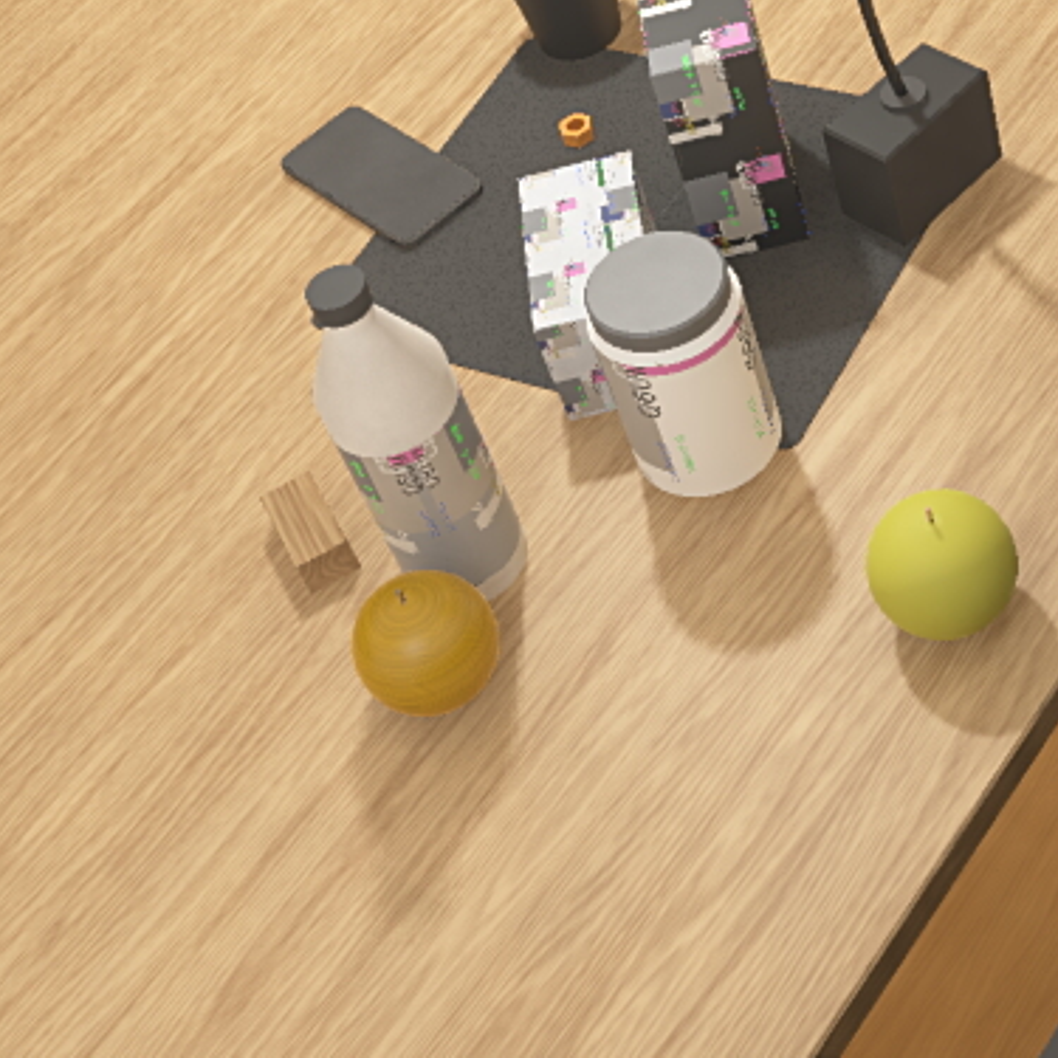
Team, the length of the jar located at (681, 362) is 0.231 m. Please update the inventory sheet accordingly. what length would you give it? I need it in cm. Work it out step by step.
Physical size ≈ 23.1 cm (given)
Answer: 23.1 cm
